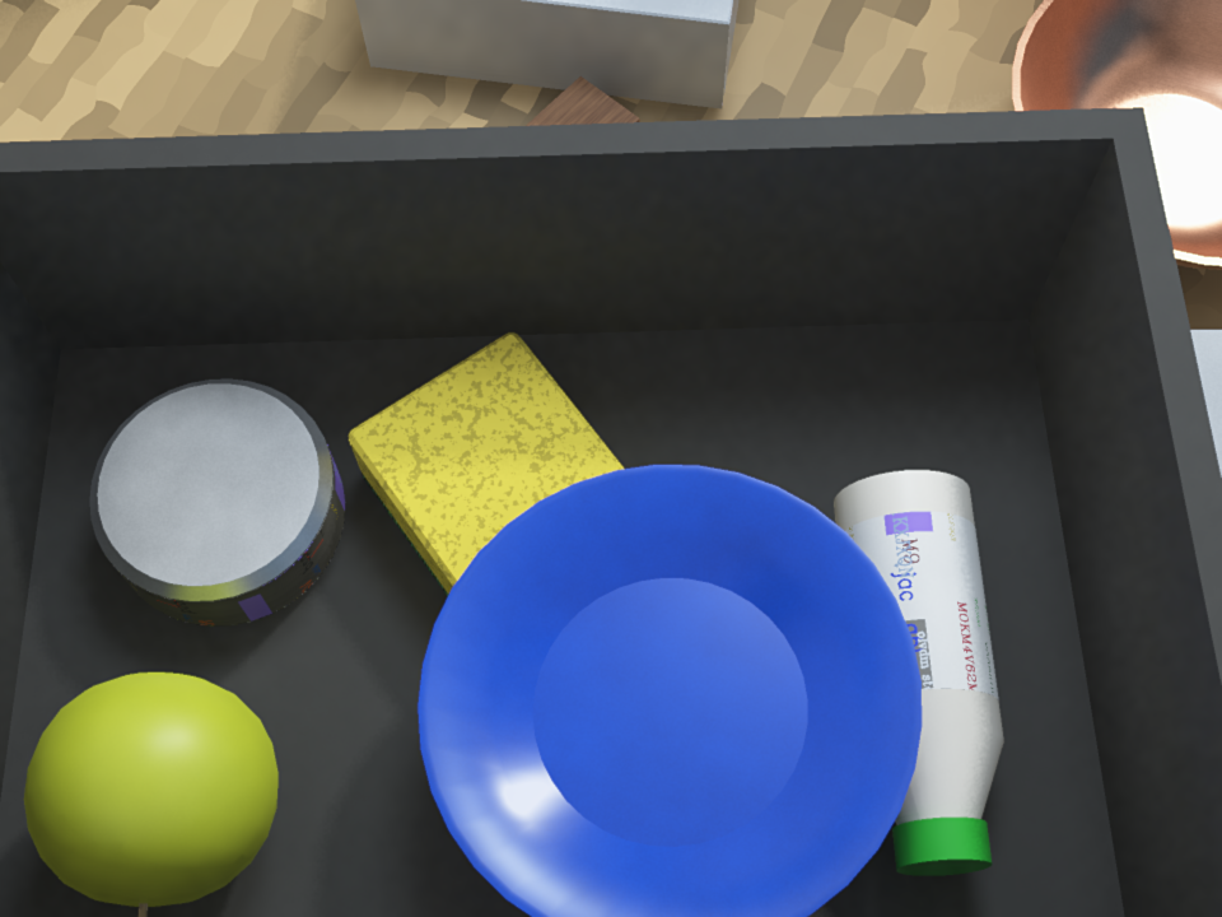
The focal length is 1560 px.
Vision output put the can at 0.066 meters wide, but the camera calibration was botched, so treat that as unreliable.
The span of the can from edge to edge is 0.083 meters.
